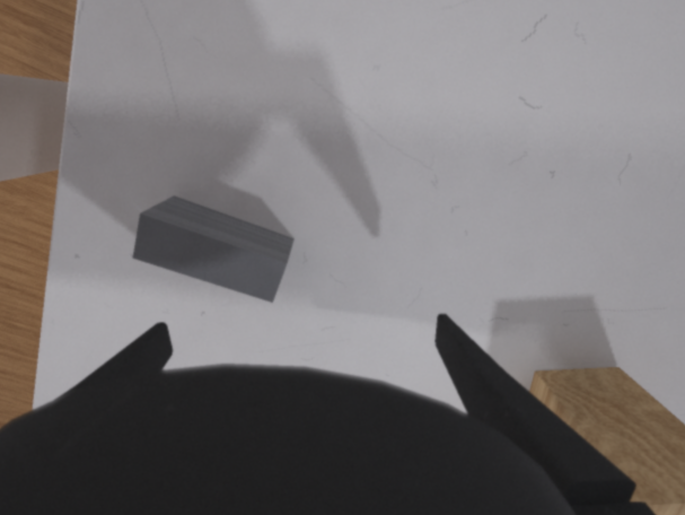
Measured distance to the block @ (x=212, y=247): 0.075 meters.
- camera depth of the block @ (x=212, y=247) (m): 0.075
